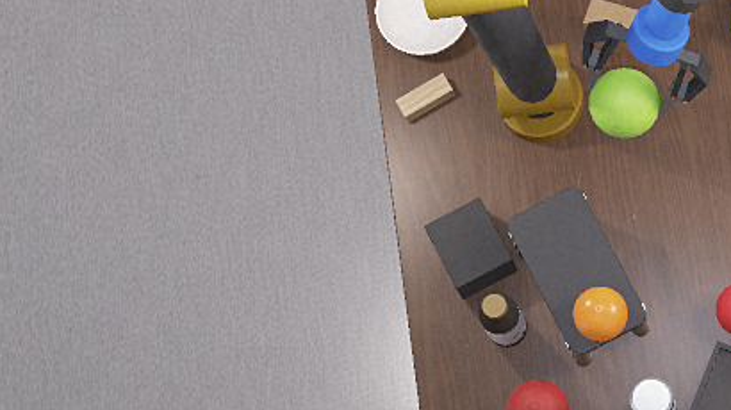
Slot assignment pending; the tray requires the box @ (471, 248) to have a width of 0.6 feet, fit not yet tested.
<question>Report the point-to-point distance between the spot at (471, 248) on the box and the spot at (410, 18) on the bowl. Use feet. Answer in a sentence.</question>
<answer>I'd say 1.2 feet.</answer>
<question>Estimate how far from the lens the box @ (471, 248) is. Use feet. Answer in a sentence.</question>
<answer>It's 8.3 feet away.</answer>
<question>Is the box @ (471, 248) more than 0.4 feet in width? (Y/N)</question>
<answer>N</answer>
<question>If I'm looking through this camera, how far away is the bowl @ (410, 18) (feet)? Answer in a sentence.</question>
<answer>I'd estimate 8.8 feet.</answer>
